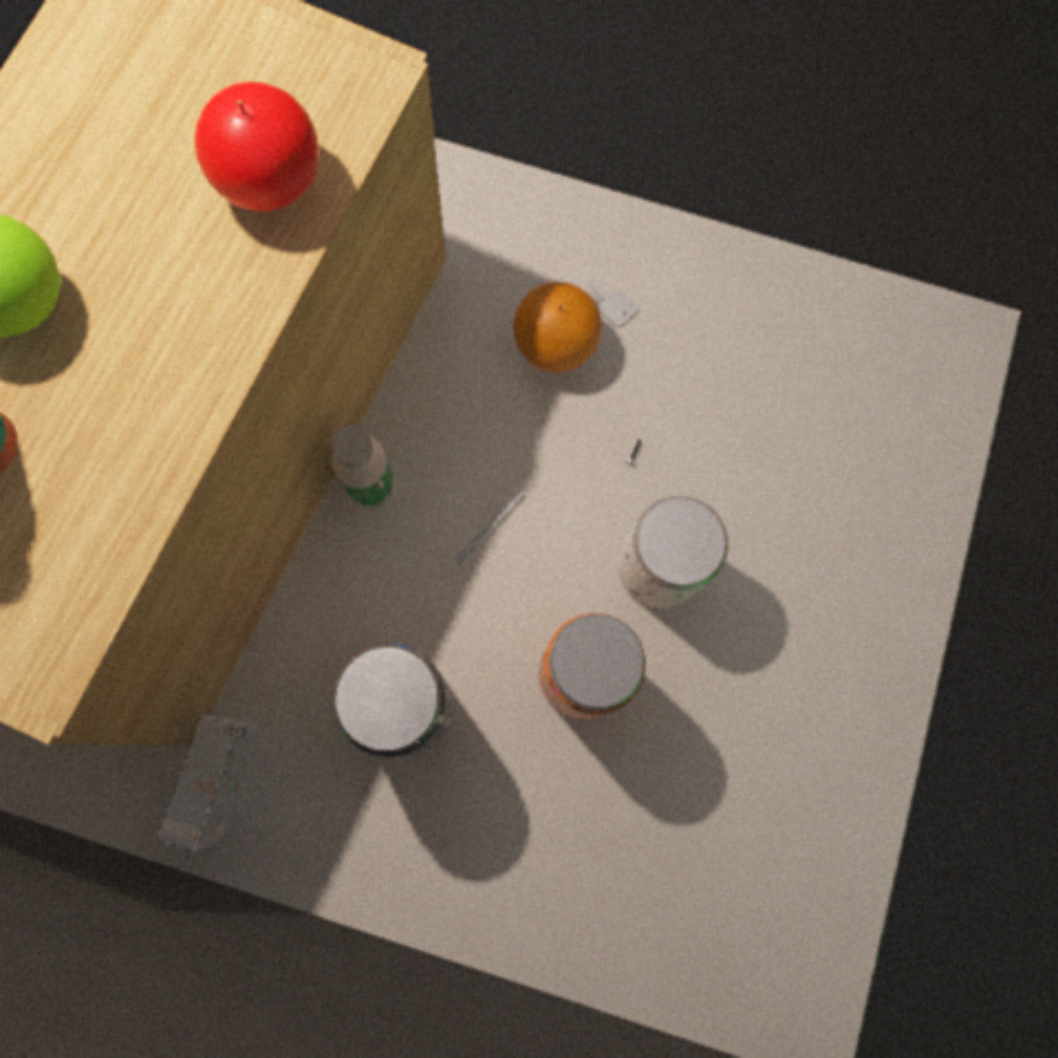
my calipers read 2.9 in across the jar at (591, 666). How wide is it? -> 2.9 in
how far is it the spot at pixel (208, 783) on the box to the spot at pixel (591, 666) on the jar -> 11.9 in
